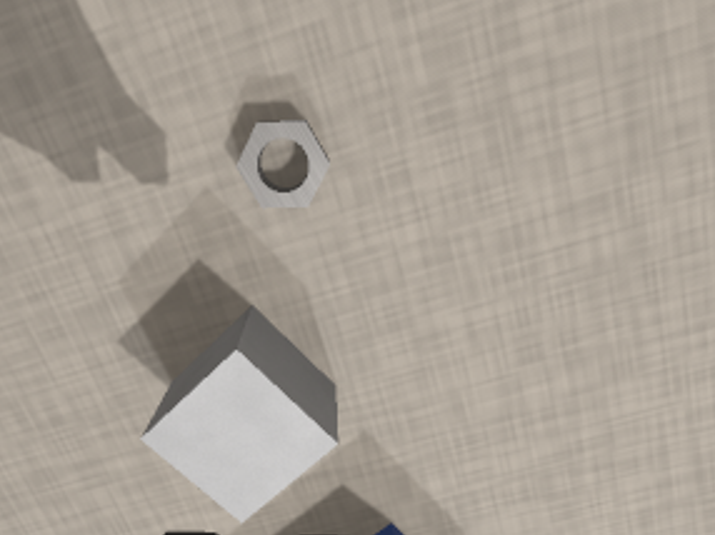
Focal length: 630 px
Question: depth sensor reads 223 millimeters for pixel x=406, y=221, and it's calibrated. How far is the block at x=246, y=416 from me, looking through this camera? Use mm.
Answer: 189 millimeters

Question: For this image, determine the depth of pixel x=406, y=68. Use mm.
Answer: 212 millimeters

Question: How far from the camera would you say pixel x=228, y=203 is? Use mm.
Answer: 218 millimeters

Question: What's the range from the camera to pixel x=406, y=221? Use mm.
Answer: 223 millimeters

